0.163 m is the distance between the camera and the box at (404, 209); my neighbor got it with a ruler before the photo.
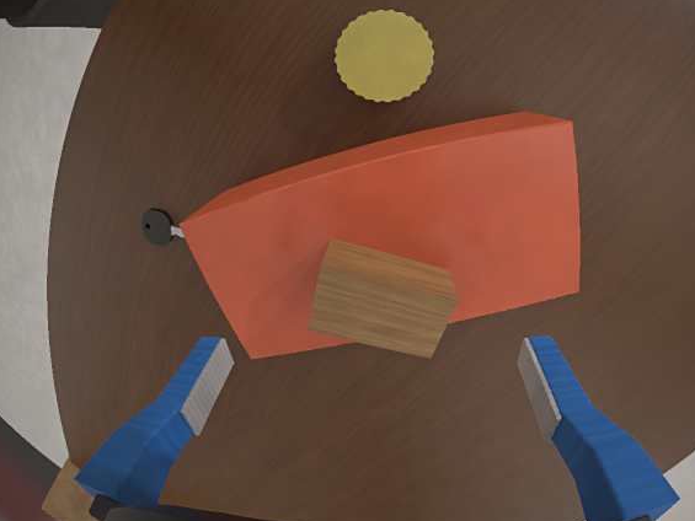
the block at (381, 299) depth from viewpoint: 0.154 m
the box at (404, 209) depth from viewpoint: 0.163 m
